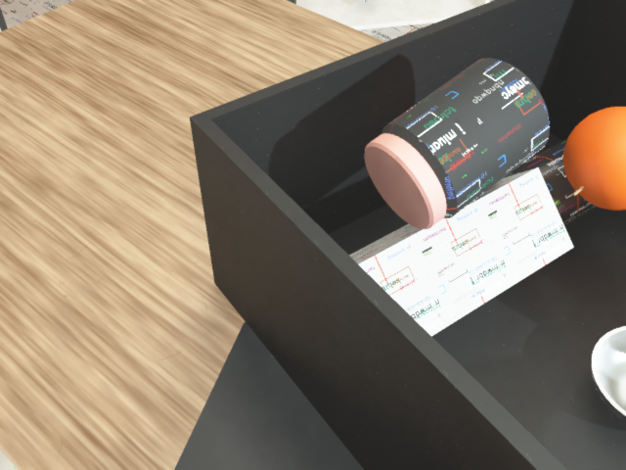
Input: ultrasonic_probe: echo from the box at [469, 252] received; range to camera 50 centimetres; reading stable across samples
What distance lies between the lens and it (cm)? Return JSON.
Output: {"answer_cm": 50}
